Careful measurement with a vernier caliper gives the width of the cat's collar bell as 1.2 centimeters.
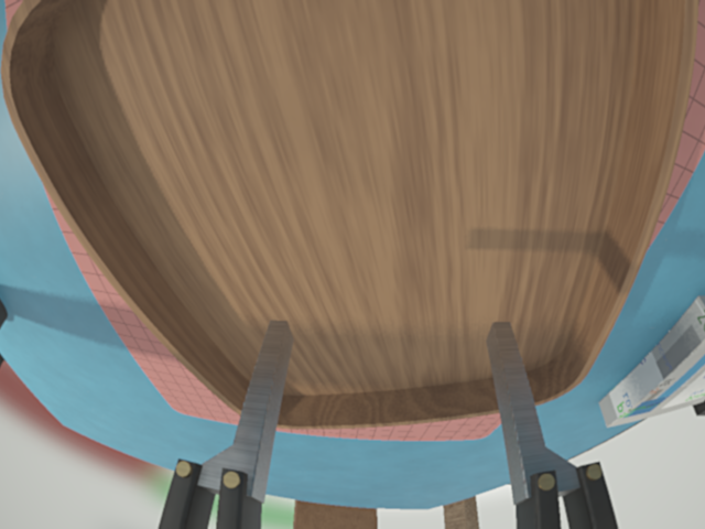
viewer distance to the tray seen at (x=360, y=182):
14.1 centimeters
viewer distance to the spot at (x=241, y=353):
23.6 centimeters
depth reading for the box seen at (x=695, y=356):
18.1 centimeters
